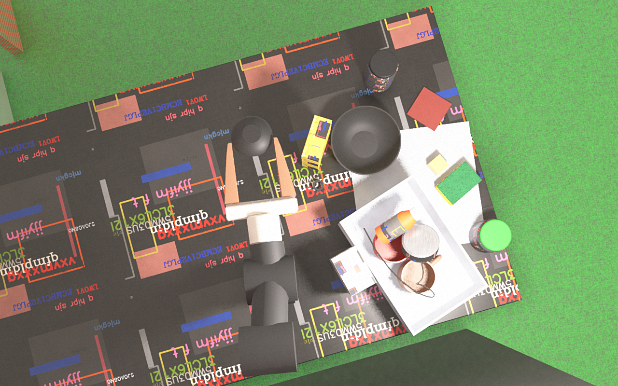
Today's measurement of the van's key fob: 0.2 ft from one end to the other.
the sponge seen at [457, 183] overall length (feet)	0.3
